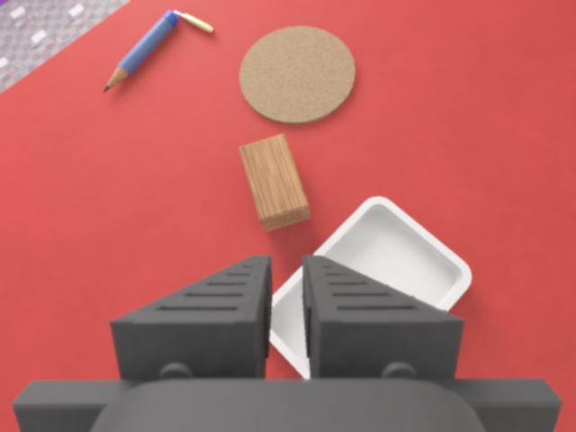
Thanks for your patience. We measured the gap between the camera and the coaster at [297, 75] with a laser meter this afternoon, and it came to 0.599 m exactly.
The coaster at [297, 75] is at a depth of 0.599 m.
